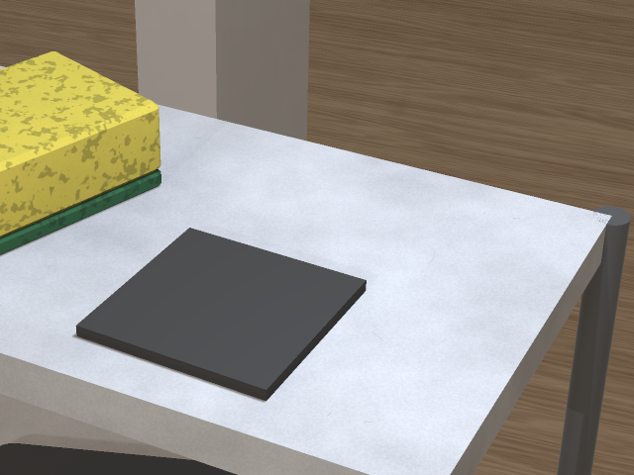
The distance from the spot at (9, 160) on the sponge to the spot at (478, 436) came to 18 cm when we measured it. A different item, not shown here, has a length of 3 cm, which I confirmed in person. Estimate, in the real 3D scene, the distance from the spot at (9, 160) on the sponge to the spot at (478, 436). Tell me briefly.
The stated value is 18 cm.
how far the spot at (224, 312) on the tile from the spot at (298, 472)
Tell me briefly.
I get 6.8 cm.
